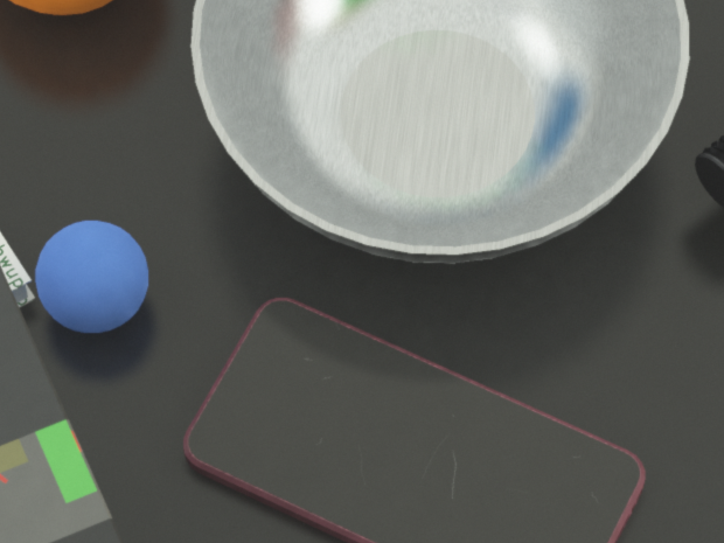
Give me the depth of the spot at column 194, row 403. 1076 mm
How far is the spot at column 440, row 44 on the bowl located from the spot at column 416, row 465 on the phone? 173 mm
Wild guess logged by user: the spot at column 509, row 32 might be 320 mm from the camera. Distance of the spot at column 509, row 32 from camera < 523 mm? no
